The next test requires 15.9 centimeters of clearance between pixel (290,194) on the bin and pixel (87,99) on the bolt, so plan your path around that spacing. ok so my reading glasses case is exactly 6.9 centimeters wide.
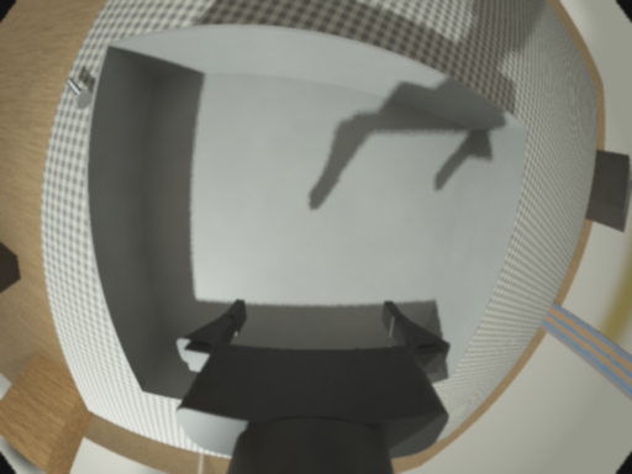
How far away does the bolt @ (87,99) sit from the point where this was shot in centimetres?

The distance from the camera to the bolt @ (87,99) is 11.2 centimeters.

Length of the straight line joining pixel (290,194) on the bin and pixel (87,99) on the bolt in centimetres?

The segment joining pixel (290,194) on the bin and pixel (87,99) on the bolt has a length of 21.5 centimeters.

